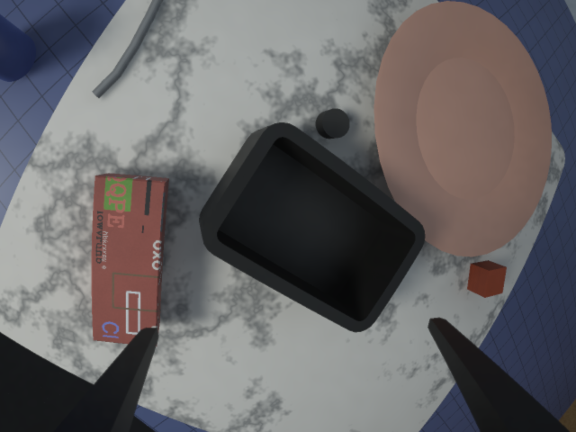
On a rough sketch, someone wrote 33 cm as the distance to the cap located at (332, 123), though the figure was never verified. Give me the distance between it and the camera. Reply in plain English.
I'd estimate 20.8 cm.
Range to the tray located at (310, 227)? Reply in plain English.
22.4 cm.
